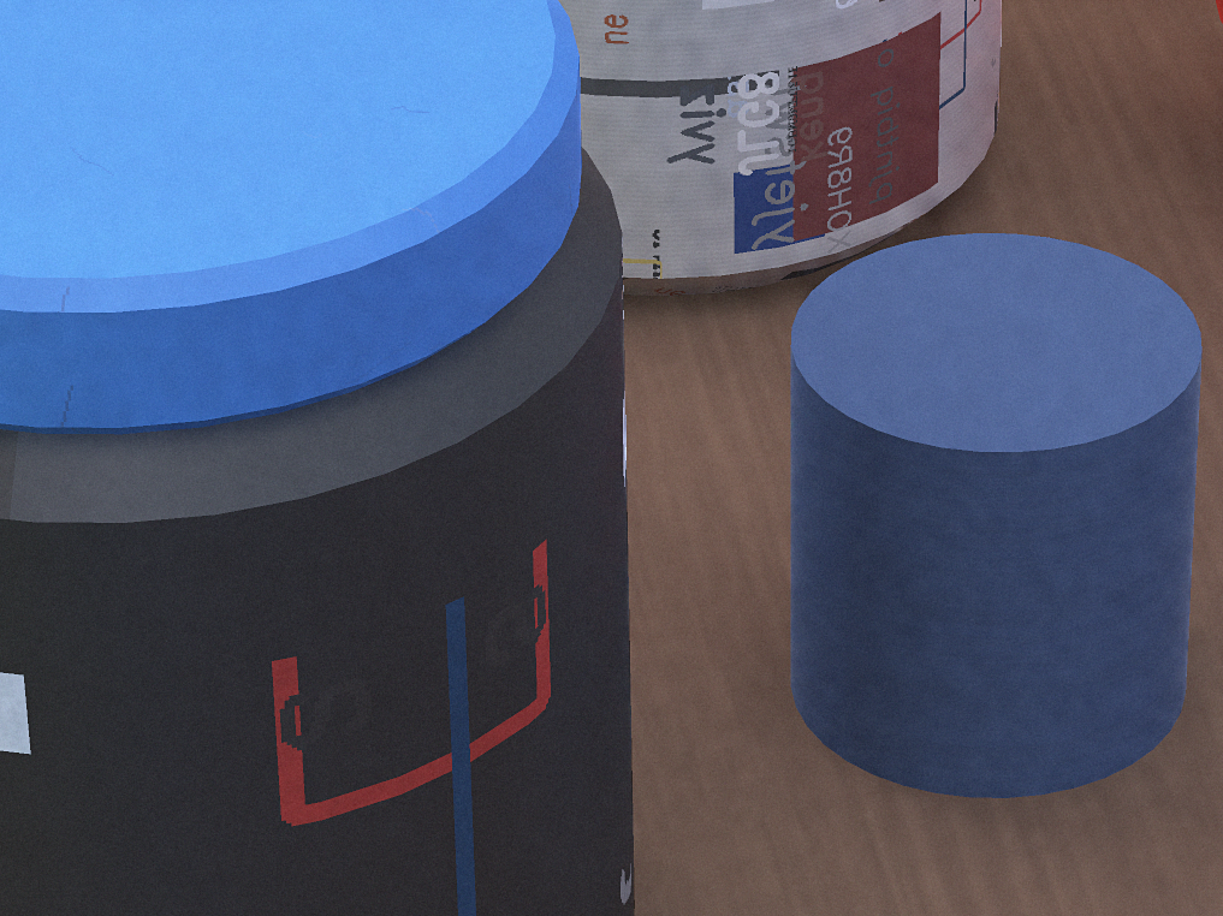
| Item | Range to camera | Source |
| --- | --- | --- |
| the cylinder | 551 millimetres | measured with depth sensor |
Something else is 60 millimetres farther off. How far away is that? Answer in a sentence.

That would be 611 millimetres.

